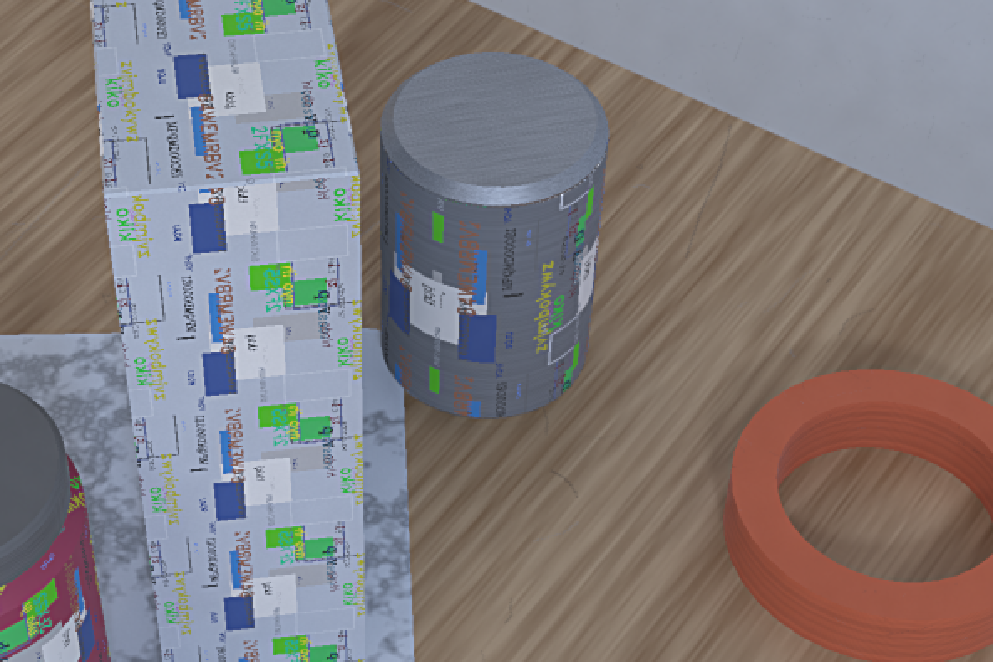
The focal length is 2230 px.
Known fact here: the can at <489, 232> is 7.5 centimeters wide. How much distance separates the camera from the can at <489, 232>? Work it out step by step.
Physical size = 7.5 cm, as given
Edge pixels: (380, 235), (598, 235)
Apparent size = 598 − 380 = 218 px
Depth = focal length × physical size ÷ apparent size = 2230 × 7.5 ÷ 218 = 76.7 cm
